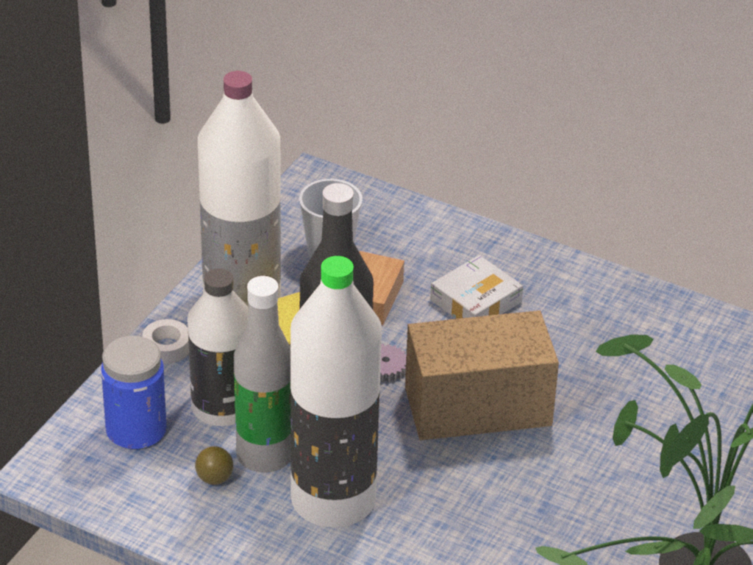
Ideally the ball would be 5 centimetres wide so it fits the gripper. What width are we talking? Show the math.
Distance: about 233.8 cm
Opposite edges: (200, 478), (227, 451)
Size in the image = sqrt((227 - 200)^2 + (478 - 451)^2) = 38 px
Focal length: about 2270 px
Actual size = distance * size in the image / focal length = 233.8 * 38 / 2270 = 3.9 cm
